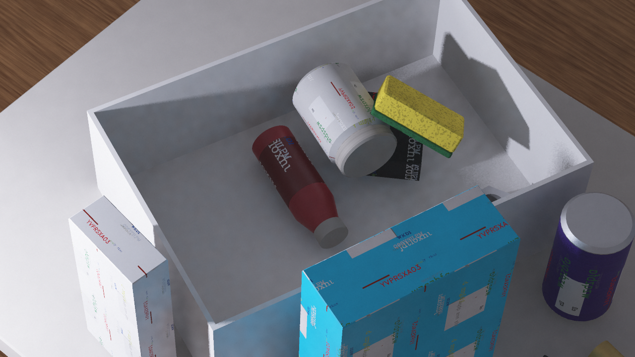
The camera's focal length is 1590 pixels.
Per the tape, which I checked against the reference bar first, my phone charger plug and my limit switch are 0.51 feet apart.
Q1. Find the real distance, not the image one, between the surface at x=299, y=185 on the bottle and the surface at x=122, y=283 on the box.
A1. Approximately 0.9 feet.

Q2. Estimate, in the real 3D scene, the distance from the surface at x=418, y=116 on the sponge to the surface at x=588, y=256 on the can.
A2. Approximately 0.7 feet.

